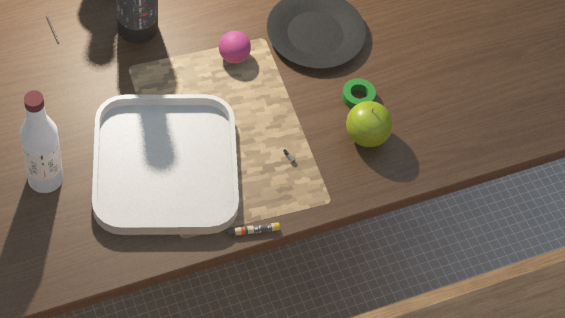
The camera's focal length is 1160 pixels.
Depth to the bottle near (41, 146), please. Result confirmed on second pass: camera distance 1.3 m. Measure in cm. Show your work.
Distance from the camera ≈ 130.0 cm (given)
There's nothing to calculate: the depth is 130.0 cm.
